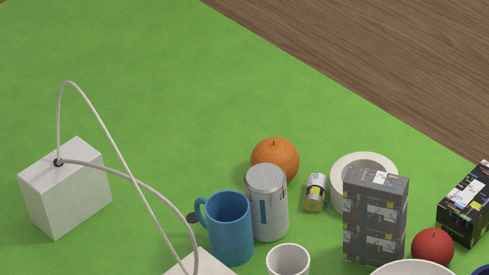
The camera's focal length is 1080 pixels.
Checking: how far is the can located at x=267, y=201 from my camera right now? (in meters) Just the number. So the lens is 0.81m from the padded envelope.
1.65
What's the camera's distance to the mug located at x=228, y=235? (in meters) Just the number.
1.64
